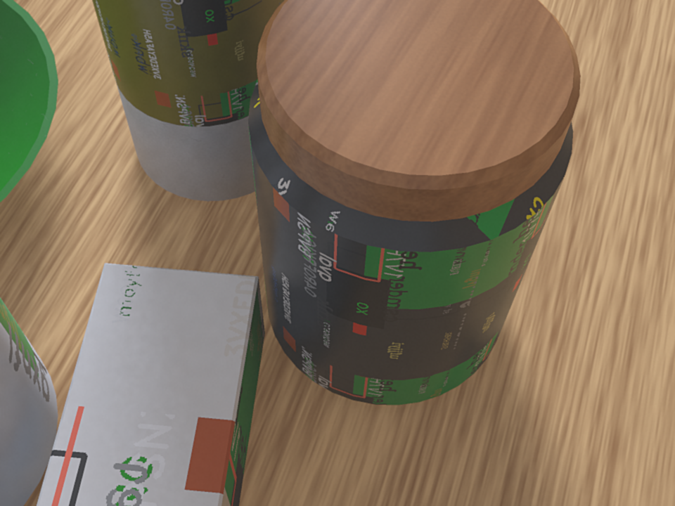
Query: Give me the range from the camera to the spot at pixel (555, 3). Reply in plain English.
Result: 35.5 centimetres or so.
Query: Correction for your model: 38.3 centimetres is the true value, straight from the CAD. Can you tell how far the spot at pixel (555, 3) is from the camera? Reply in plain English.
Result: It's 38.3 centimetres.
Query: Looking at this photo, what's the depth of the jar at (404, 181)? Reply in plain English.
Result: 17.6 centimetres.
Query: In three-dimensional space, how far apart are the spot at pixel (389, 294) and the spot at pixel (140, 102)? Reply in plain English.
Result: 12.4 centimetres
